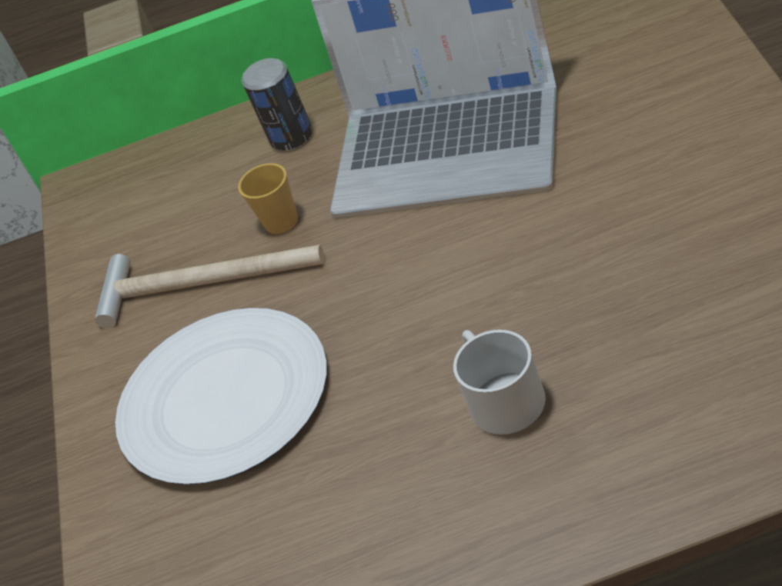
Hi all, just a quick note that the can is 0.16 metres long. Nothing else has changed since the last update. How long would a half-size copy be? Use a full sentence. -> That comes to 0.08 metres.
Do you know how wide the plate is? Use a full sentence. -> The plate has a width of 0.32 metres.
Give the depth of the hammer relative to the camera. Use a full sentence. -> The scene depth at the hammer is 2.24 metres.
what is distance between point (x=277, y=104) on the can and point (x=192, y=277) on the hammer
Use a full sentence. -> Between point (x=277, y=104) on the can and point (x=192, y=277) on the hammer, the distance is 0.34 metres.
